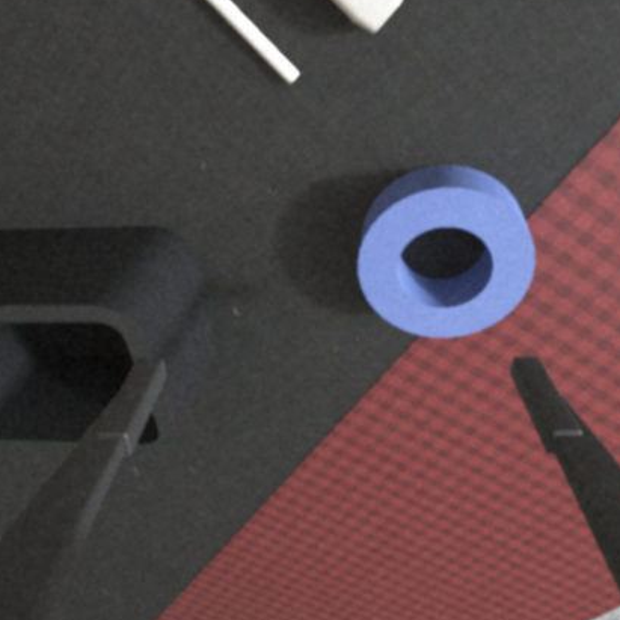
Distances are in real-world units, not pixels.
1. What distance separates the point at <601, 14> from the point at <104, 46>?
~14.9 centimetres
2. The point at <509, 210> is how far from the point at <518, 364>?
~5 centimetres
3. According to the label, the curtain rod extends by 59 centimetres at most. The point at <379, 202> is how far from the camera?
~18.7 centimetres
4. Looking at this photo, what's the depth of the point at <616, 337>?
~21.3 centimetres
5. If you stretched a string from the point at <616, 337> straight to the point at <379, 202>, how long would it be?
~11.2 centimetres
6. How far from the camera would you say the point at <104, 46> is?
~17.8 centimetres
